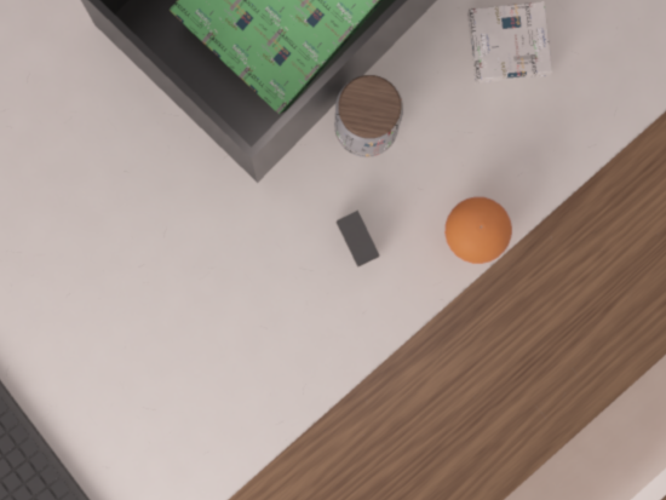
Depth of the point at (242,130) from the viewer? 2.34 m
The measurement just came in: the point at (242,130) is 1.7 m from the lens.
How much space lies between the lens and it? 1.7 m
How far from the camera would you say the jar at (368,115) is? 1.59 m
